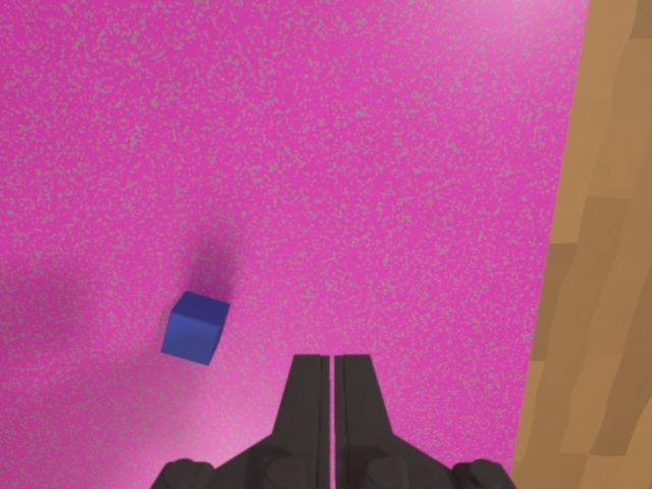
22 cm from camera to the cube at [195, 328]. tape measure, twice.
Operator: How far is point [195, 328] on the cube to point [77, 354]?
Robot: I get 9.3 cm.
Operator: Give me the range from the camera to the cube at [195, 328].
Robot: Using the given value, 22 cm.
